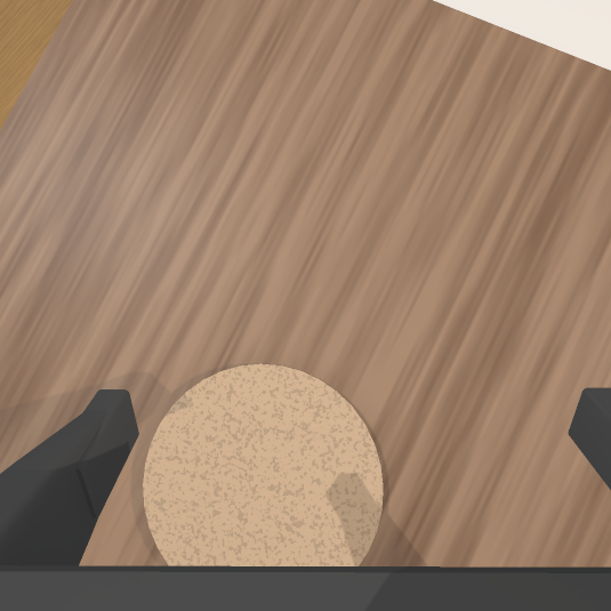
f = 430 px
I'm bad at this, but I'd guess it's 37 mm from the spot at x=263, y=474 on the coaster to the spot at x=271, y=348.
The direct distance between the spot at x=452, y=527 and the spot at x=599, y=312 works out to 103 mm.
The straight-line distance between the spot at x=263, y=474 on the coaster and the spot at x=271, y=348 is 50 mm.
